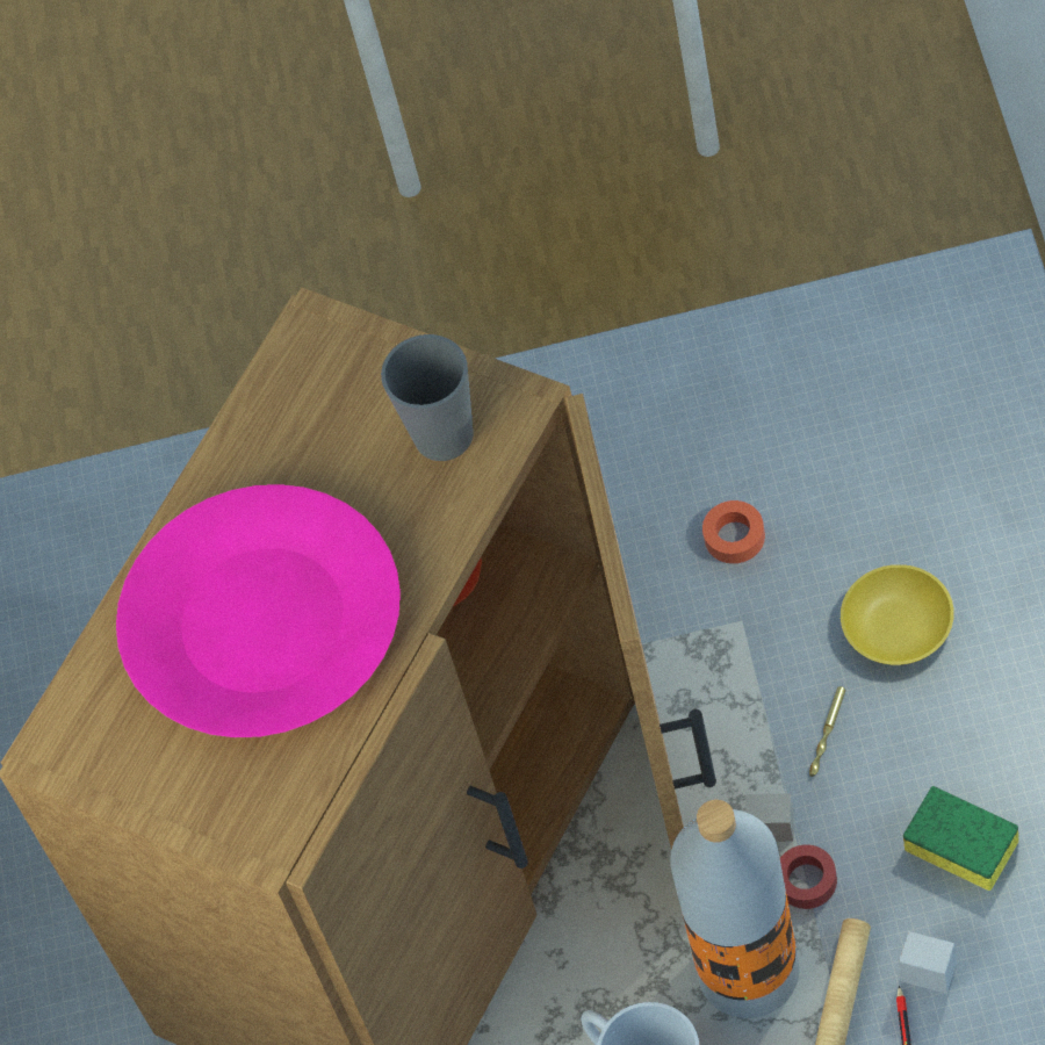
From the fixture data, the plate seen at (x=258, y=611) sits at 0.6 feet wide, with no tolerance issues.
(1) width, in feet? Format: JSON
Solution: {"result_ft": 0.6}
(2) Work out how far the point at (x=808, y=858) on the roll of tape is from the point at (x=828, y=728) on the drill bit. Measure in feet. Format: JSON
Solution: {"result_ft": 0.4}
